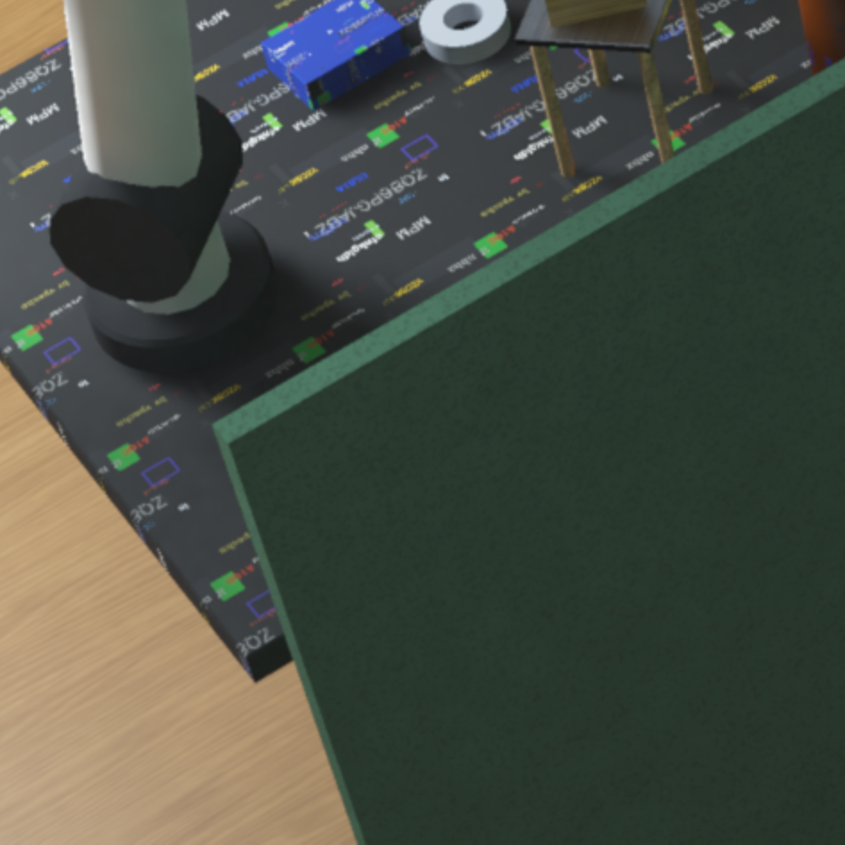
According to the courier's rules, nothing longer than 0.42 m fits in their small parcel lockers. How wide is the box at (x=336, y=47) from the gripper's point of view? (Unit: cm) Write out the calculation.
Depth ~ 320.5 cm
Endpoints: (282, 79), (390, 16)
Apparent size = sqrt((390 - 282)**2 + (79 - 16)**2) = 125 px
Focal length ~ 4160 px
Real size = depth * apparent size / focal length = 320.5 * 125 / 4160 = 9.6 cm
